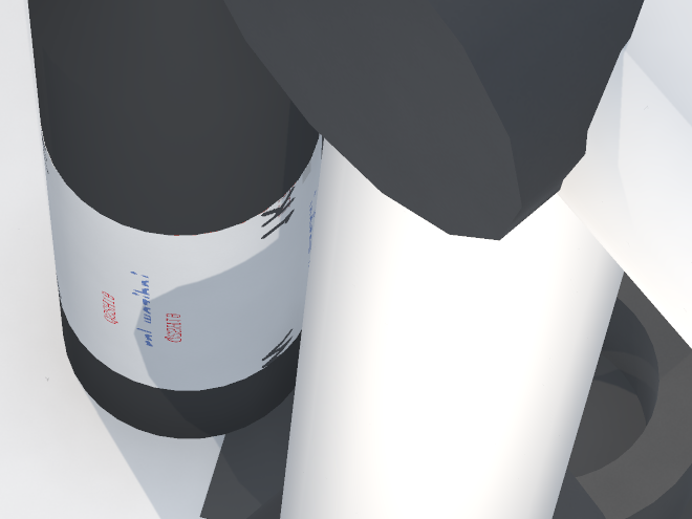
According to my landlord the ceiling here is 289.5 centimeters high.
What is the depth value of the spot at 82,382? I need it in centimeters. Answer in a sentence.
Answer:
The depth of the spot at 82,382 is 138.5 centimetres.
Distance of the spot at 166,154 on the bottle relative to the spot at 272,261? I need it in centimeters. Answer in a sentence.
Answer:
Taking depth into account, the spot at 166,154 on the bottle and the spot at 272,261 are 9.8 centimetres apart.
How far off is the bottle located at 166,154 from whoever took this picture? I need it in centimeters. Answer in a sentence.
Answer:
Measured from the camera, the bottle located at 166,154 is 119.3 centimetres away.
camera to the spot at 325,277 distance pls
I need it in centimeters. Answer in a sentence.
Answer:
Relative to the camera, the spot at 325,277 sits at a depth of 92.7 centimetres.
